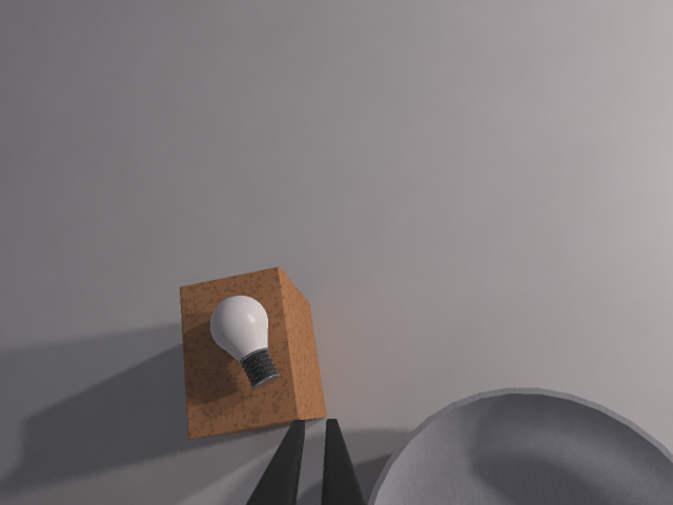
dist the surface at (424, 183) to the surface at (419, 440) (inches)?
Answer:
Around 7 in
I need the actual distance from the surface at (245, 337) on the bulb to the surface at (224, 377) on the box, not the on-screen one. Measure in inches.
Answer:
Around 1.3 in
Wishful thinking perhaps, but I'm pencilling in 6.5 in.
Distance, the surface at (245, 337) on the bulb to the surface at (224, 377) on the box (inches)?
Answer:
Around 1.3 in
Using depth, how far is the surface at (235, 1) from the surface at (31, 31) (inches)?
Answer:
Around 7.9 in
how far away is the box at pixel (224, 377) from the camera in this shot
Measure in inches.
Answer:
Around 8.8 in
